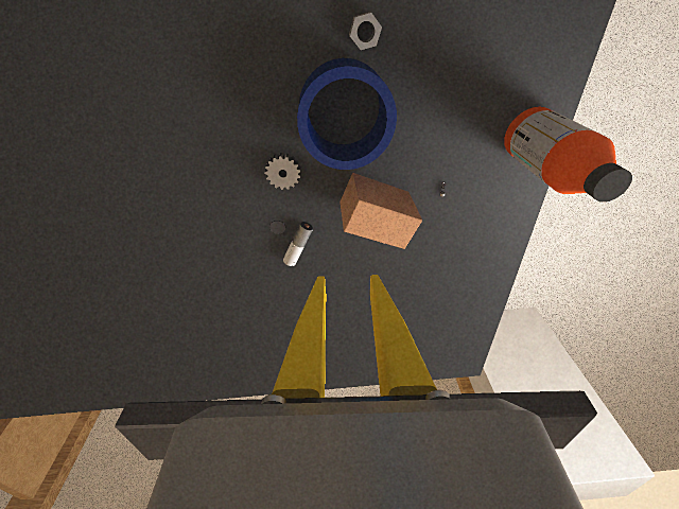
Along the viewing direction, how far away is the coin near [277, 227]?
0.437 meters
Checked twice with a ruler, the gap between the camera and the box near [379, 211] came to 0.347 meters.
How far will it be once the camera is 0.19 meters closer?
0.157 meters
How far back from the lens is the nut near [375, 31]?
0.295 meters
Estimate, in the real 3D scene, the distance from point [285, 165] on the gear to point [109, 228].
0.243 meters
